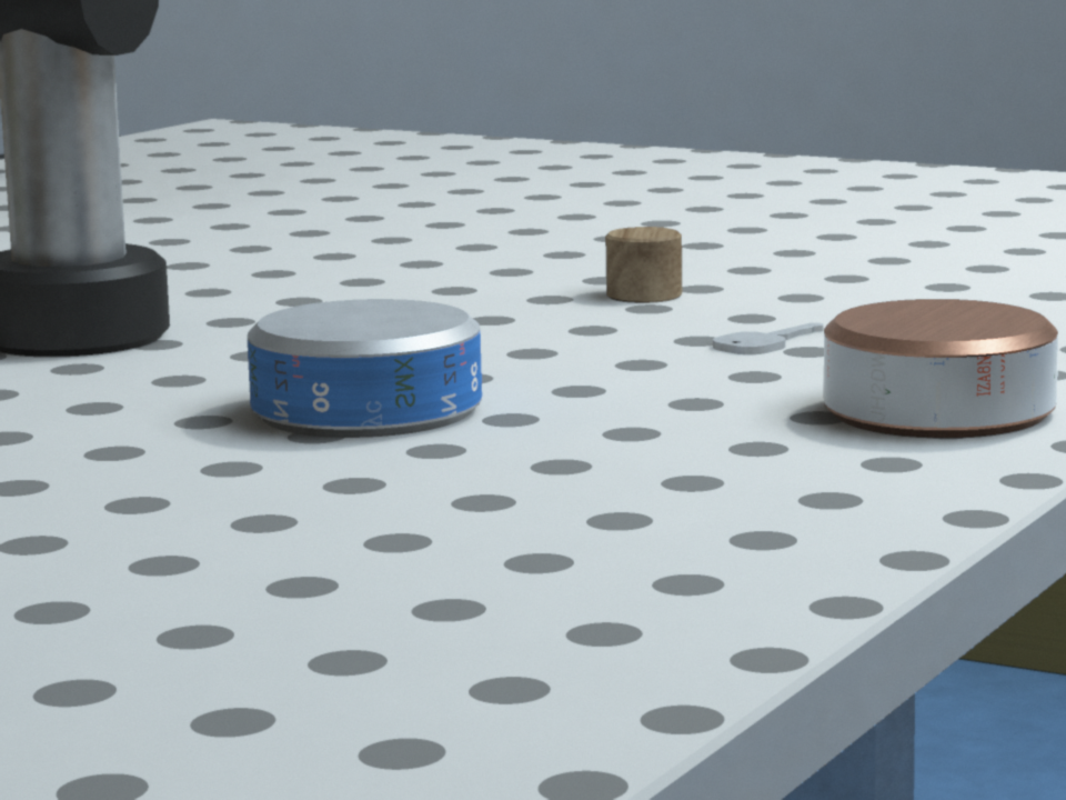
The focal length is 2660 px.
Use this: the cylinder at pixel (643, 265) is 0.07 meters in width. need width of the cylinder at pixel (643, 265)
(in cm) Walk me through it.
Physical size = 7.0 cm, as given
So the width is 7.0 cm.
